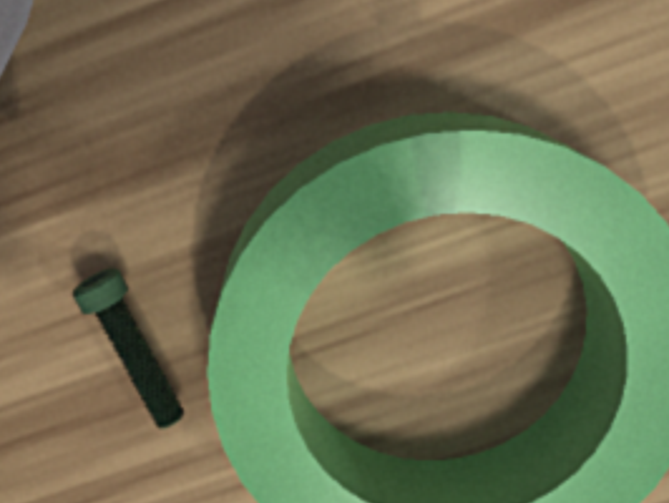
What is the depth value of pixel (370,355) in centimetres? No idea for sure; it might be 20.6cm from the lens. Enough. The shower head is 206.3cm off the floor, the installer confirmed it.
19.8cm
